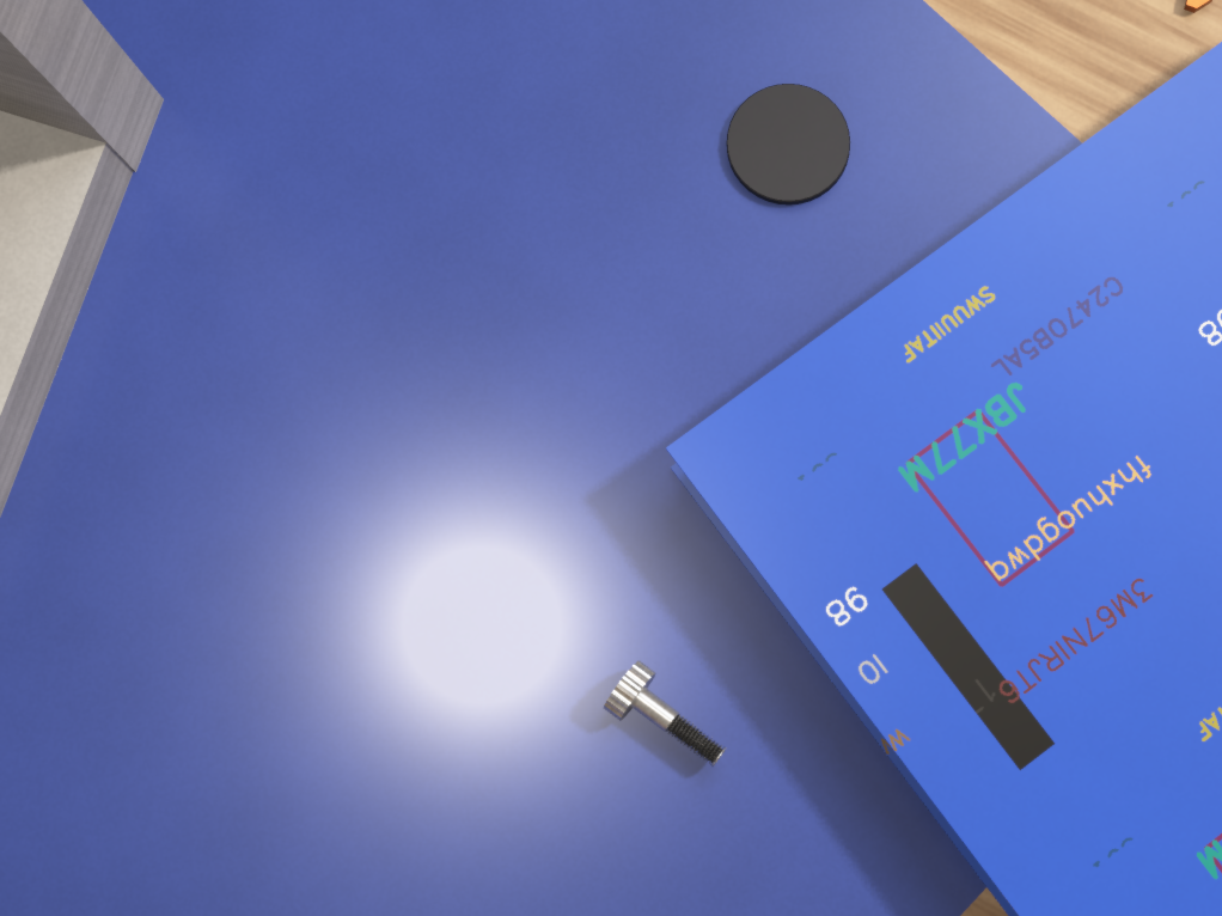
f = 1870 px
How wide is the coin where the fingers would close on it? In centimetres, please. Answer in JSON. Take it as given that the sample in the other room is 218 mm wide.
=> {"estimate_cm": 2.1}
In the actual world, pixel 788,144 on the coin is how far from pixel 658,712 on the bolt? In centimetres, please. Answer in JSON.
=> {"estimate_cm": 10}
